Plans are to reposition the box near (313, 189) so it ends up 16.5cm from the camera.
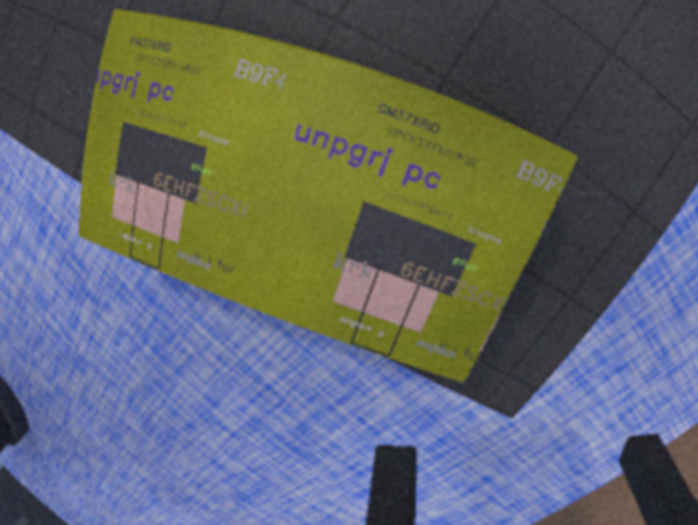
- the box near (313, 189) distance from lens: 14.6cm
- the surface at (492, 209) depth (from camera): 13.7cm
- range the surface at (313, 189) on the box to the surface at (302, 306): 4.5cm
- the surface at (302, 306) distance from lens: 16.3cm
